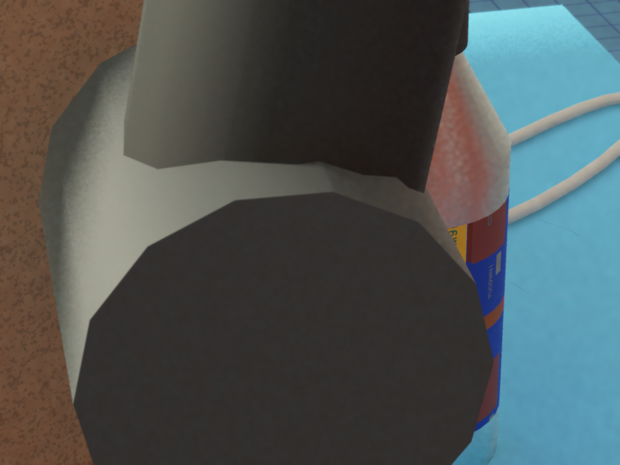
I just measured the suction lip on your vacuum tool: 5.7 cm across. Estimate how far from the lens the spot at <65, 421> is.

49.5 cm

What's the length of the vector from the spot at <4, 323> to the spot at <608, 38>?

224.3 cm

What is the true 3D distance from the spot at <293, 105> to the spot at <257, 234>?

2.2 cm

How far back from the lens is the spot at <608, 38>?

266.6 cm

